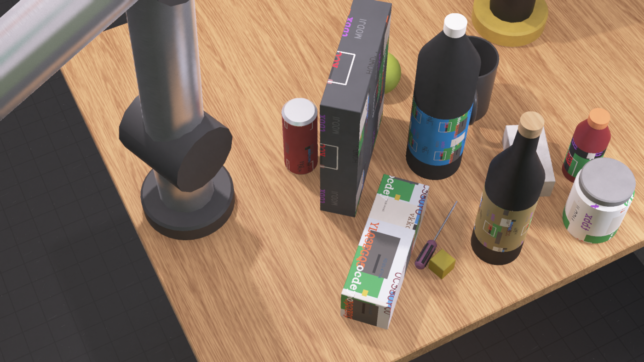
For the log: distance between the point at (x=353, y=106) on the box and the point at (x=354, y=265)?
approx 0.8 feet
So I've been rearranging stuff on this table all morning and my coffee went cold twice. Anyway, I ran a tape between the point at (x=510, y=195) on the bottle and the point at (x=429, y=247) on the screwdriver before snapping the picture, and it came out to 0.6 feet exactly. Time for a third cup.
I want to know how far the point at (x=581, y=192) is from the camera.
4.3 feet from the camera.
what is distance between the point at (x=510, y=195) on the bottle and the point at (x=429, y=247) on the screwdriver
No need to estimate: it's 0.6 feet.
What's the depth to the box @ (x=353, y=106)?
4 feet from the camera.
